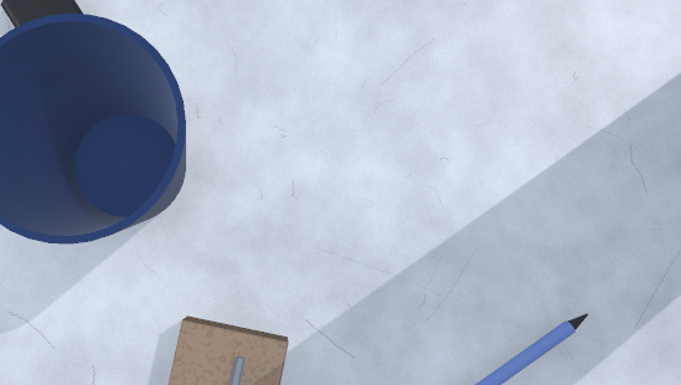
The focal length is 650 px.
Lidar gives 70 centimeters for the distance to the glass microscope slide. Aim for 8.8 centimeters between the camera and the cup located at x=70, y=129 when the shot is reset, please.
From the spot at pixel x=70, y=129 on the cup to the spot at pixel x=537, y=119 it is 24.3 centimeters.
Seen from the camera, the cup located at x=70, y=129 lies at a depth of 30.8 centimeters.
